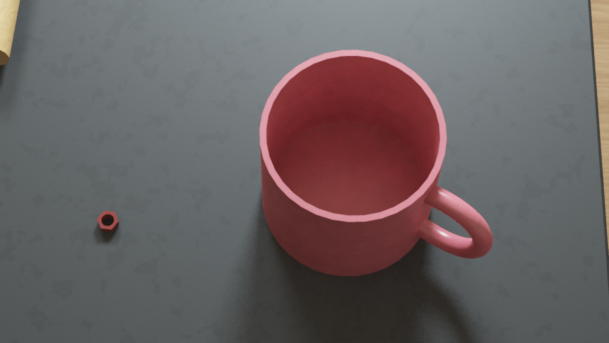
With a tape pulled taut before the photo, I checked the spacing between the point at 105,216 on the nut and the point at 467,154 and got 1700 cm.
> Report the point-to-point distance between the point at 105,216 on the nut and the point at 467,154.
I think there's been a mix-up: it looks like 19.2 cm, not 1700 cm.
